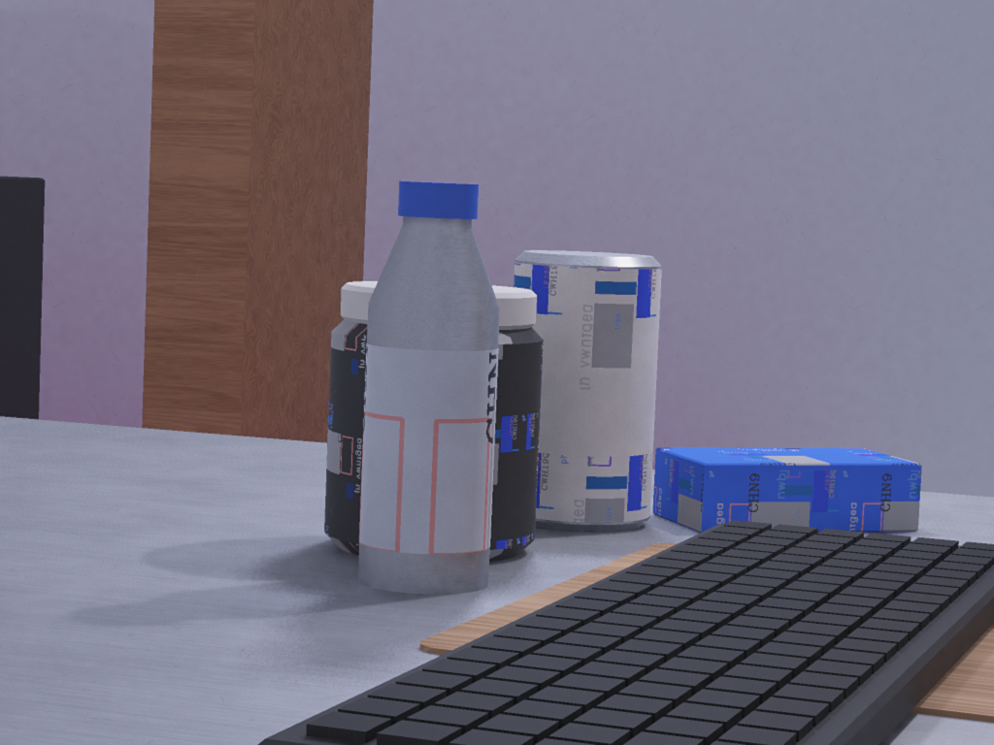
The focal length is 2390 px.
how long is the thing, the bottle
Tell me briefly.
Approximately 6 inches.
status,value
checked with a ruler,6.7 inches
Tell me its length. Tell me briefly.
The stated value is 6.7 inches.
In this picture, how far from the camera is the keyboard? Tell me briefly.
It's 31.1 inches away.
